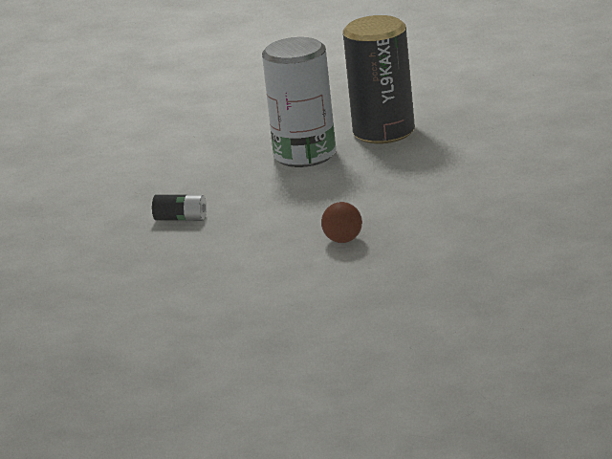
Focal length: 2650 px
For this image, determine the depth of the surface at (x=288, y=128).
about 273 cm

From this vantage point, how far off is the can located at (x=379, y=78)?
about 275 cm

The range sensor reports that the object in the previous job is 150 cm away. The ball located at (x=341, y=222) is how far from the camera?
about 255 cm

